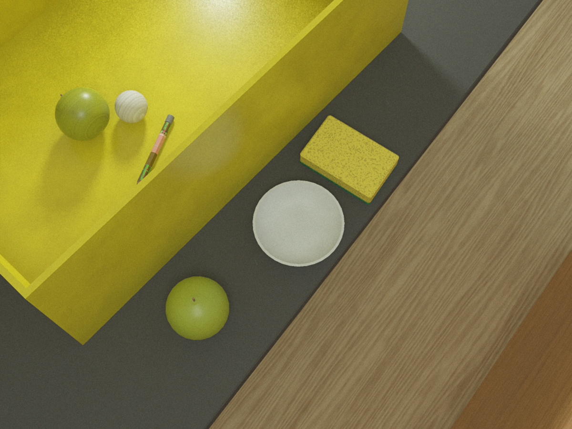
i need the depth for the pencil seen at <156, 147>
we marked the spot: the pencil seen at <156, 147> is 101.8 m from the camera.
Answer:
It looks closer to 101.8 centimeters, so I'd double-check that 101.8 m.
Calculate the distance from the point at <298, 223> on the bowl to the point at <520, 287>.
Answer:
92.5 centimeters
